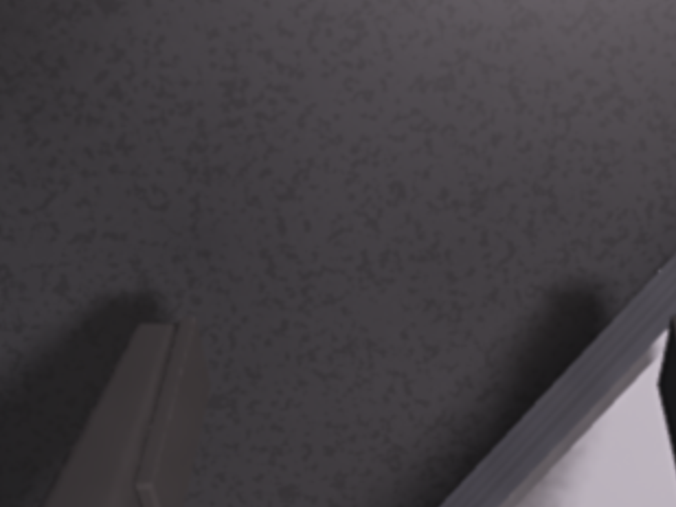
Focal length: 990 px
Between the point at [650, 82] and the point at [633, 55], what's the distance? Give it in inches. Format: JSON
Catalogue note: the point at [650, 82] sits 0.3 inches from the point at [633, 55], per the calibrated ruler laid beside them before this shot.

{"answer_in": 0.3}

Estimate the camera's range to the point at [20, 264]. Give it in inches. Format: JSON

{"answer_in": 8.9}

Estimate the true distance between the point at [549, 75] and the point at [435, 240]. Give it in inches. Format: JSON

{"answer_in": 1.8}

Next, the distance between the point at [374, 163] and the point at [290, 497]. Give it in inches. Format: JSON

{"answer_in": 3.5}

